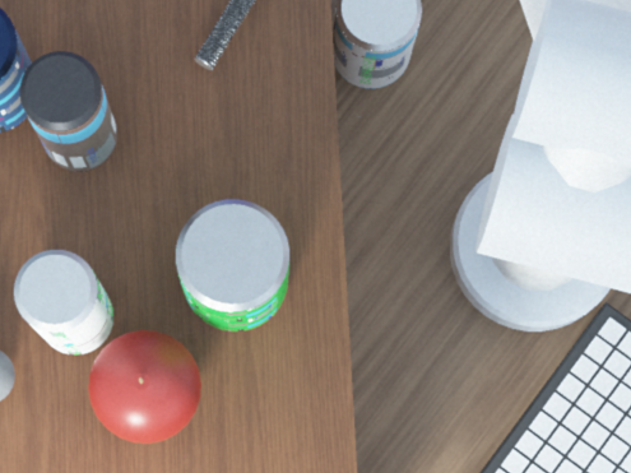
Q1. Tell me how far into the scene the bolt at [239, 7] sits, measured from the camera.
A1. 52 in

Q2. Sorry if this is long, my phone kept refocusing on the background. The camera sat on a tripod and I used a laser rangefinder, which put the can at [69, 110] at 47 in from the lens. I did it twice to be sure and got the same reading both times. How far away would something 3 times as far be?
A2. 141 in

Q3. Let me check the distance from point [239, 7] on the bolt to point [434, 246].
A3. 12.1 in

